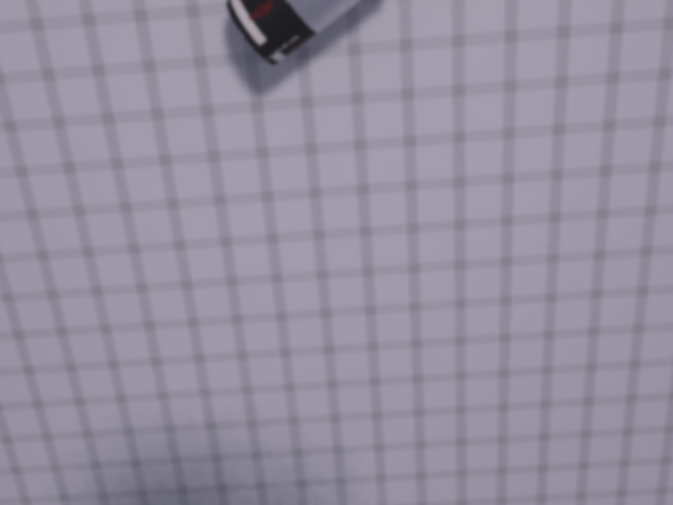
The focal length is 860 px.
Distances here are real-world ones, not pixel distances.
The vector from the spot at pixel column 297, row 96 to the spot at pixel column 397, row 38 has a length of 51 millimetres.
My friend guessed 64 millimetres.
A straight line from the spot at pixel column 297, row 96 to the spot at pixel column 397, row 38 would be 51 millimetres long.
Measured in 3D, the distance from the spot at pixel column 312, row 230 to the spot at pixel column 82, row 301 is 123 millimetres.
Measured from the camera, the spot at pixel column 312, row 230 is 418 millimetres away.
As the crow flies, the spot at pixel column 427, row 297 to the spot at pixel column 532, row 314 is 55 millimetres.
